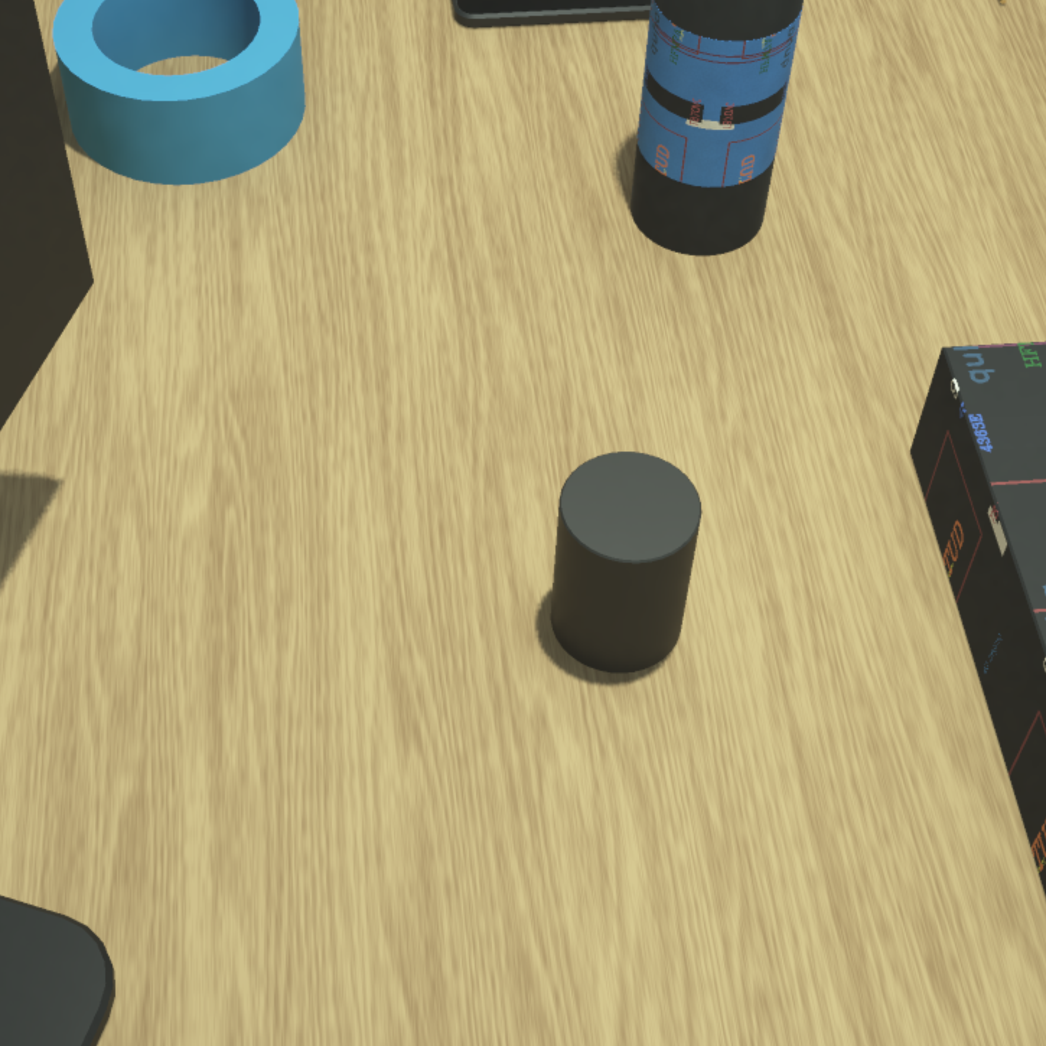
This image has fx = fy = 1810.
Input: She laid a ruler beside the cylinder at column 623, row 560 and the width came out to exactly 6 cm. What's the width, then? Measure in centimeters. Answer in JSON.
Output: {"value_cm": 6}
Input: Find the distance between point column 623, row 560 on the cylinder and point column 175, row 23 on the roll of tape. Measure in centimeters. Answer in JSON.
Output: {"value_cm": 52.3}
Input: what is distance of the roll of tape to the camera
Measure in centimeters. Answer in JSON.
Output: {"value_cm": 111.5}
